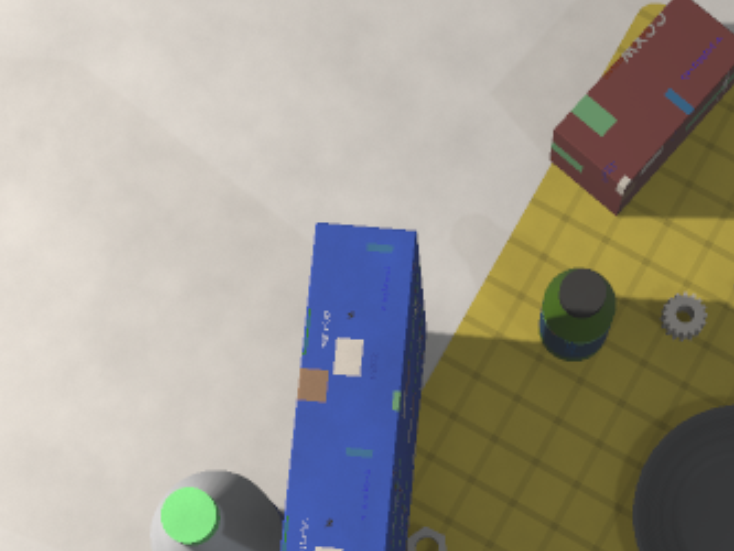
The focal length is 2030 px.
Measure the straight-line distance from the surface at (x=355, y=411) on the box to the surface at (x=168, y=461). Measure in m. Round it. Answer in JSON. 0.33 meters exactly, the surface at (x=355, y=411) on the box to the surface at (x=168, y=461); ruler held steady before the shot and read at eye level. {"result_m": 0.33}
